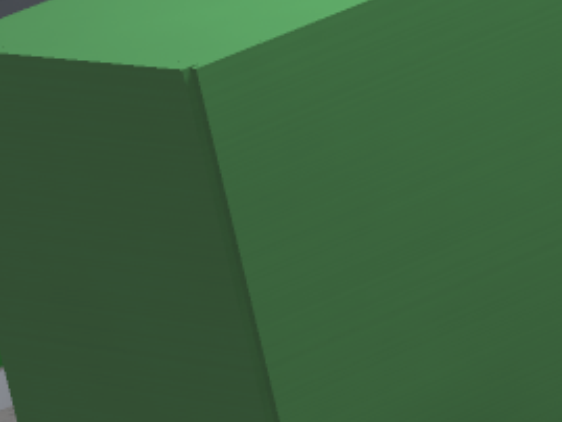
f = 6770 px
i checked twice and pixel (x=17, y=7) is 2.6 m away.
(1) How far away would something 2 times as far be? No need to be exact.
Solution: 5.2 m.
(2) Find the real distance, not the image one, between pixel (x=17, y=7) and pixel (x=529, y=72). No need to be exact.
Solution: Approx. 0.3 m.
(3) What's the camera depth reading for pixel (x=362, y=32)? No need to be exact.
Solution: Approx. 2.3 m.
